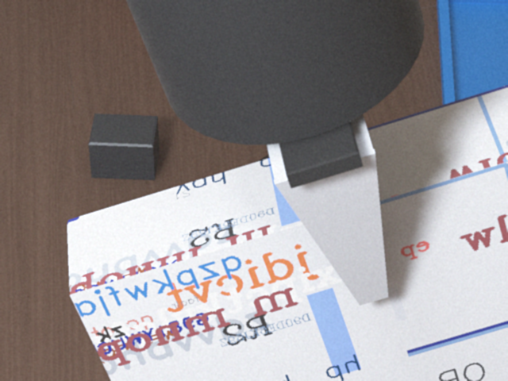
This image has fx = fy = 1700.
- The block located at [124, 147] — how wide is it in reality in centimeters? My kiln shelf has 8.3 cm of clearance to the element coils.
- Looks like 4.1 cm.
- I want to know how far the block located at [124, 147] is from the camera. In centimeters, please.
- I'd say 93.6 cm.
